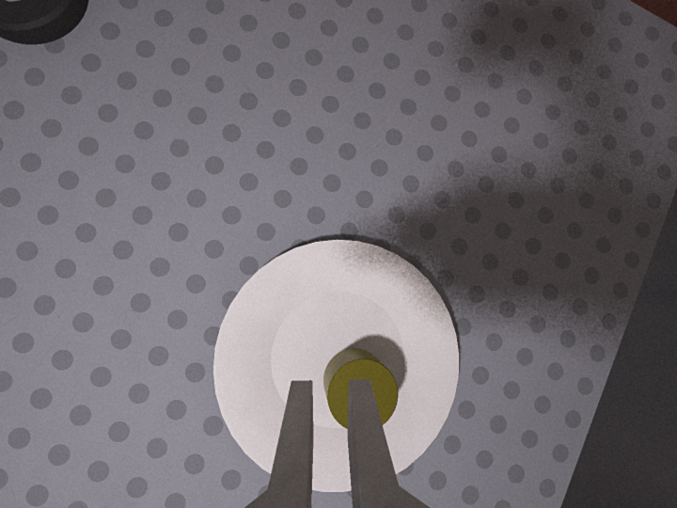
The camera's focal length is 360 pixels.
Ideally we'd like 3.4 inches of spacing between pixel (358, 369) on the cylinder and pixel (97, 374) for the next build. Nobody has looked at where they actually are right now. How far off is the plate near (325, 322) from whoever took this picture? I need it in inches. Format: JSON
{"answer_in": 11.9}
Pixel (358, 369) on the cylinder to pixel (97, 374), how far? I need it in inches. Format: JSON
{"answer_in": 8.1}
